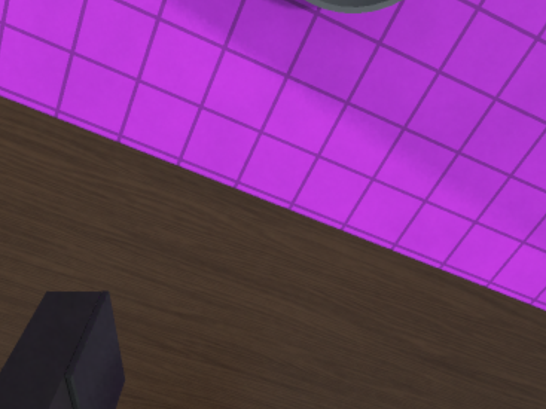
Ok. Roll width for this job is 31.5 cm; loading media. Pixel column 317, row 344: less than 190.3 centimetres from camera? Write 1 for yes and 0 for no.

1

